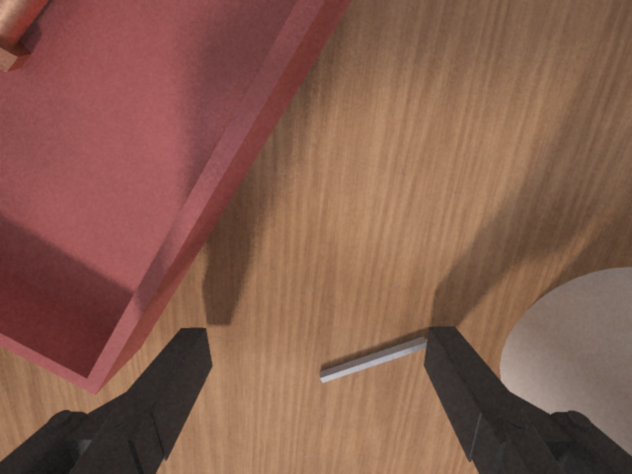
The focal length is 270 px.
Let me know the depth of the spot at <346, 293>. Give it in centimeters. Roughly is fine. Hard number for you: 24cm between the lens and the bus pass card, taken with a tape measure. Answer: 11
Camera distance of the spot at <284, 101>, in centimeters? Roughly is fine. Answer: 9
